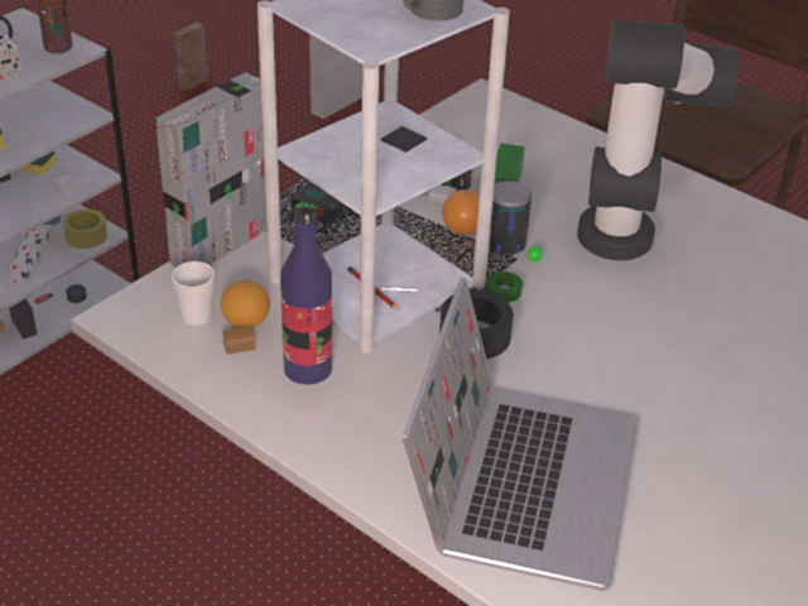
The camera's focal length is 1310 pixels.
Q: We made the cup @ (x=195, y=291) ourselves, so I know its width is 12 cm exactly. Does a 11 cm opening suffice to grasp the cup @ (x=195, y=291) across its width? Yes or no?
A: No
